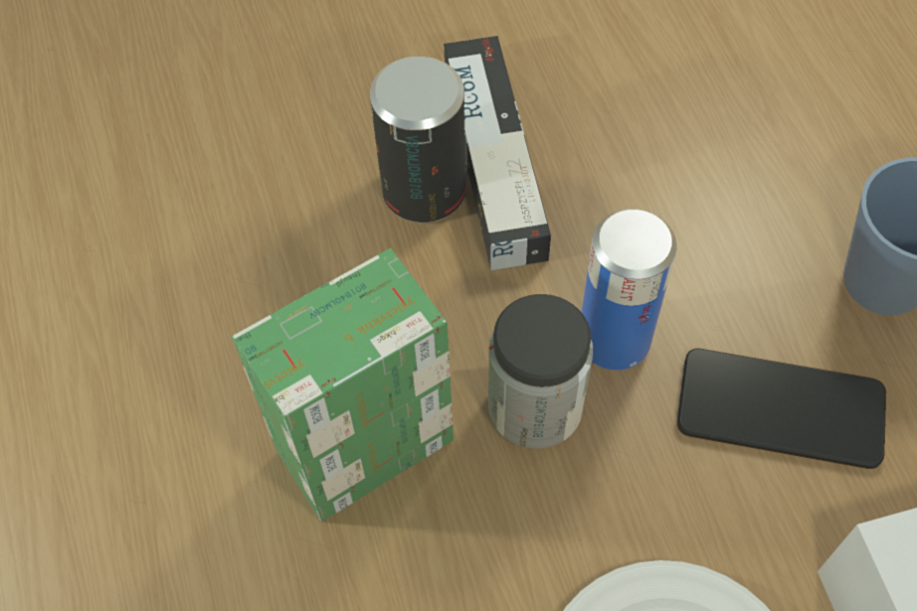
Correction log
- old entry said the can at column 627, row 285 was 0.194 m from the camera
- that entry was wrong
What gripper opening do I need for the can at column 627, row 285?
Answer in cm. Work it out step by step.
Depth ≈ 74.6 cm
Edge pixels: (586, 279), (663, 299)
Apparent span = √((663 - 586)² + (299 - 279)²) = 80 px
Focal length ≈ 1150 px
Real span = depth · apparent span / focal length = 74.6 · 80 / 1150 = 5.2 cm
